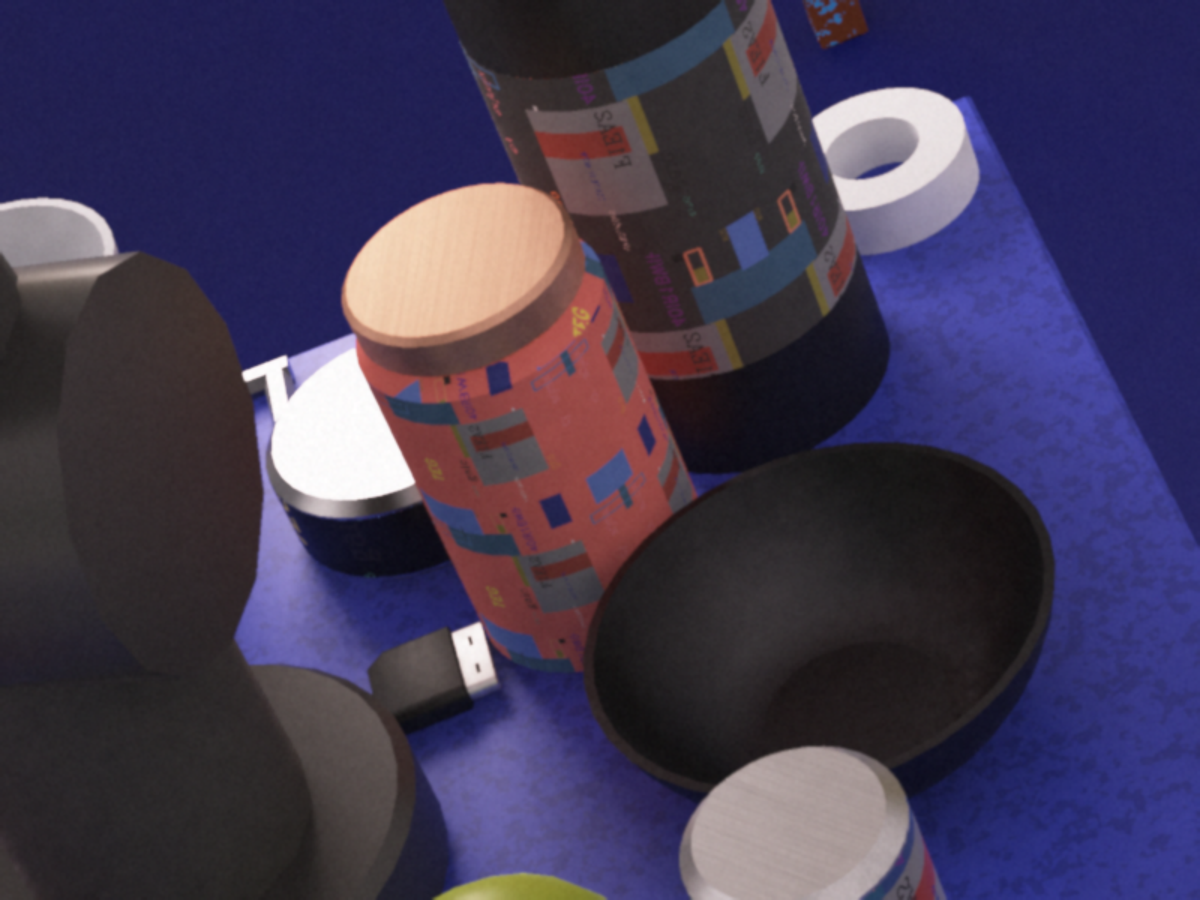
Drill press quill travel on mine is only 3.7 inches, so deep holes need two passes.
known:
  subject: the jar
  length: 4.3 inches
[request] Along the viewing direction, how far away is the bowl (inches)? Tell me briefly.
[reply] The camera is separated from the bowl by 37 inches.
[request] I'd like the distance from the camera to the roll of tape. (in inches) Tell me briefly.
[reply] The depth of the roll of tape is 41.1 inches.
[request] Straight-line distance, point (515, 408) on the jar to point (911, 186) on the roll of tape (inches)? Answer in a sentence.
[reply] A straight line from point (515, 408) on the jar to point (911, 186) on the roll of tape would be 7.7 inches long.
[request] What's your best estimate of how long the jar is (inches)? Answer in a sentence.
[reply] The true length of the jar, not its pixel size, is 4.3 inches.
